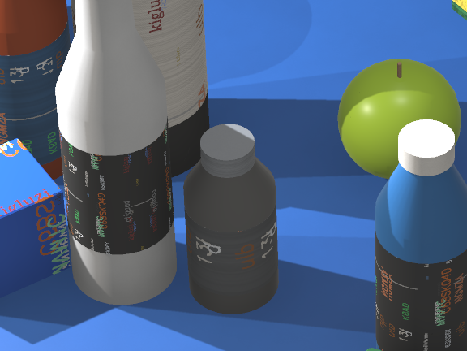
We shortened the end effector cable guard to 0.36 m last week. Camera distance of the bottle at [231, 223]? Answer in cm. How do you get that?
Physical size ≈ 5.0 cm
Edge pixels: (185, 221), (275, 216)
Apparent size = √((275 - 185)² + (221 - 216)²) = 90 px
Focal length ≈ 3130 px
Depth = focal length · physical size / apparent size = 3130 · 5.0 / 90 = 173.9 cm
